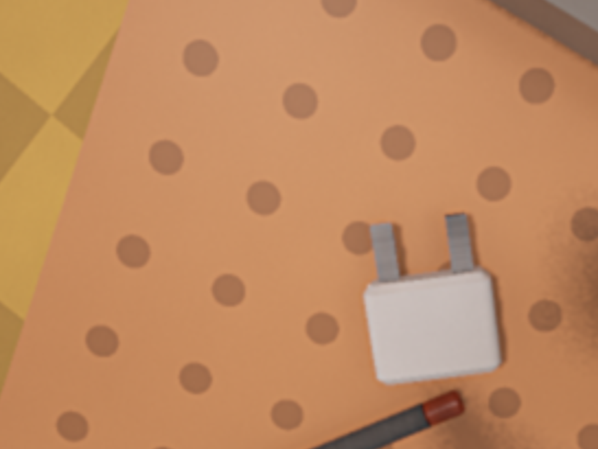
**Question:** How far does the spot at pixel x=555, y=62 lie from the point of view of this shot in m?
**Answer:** 0.201 m.

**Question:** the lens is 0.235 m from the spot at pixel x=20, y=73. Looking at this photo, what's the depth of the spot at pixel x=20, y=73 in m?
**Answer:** 0.235 m.

